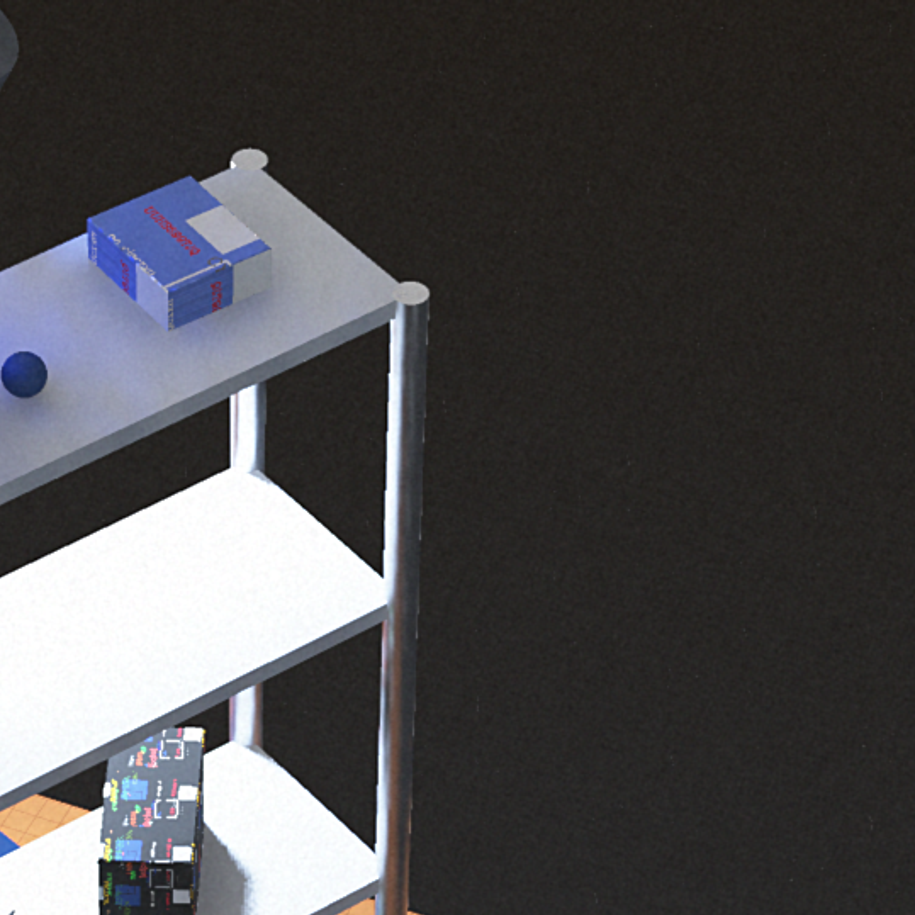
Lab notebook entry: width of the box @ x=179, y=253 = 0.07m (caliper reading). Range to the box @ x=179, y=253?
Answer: 2.78m
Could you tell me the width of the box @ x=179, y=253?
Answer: 0.07m
